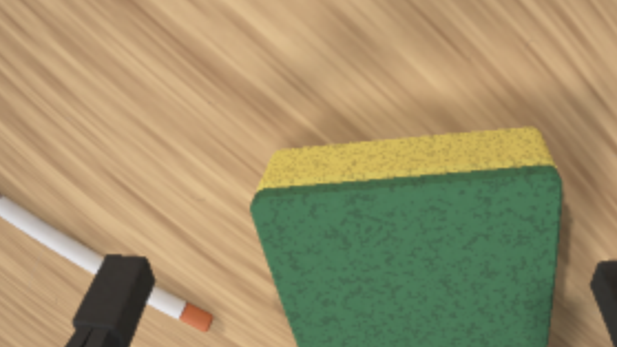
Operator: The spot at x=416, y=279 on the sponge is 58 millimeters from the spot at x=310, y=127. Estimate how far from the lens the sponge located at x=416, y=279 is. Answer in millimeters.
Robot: 153
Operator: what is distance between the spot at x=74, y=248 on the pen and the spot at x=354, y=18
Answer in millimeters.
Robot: 150
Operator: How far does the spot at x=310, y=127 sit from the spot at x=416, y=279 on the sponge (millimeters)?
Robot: 58
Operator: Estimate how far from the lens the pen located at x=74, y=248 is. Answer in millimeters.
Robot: 209
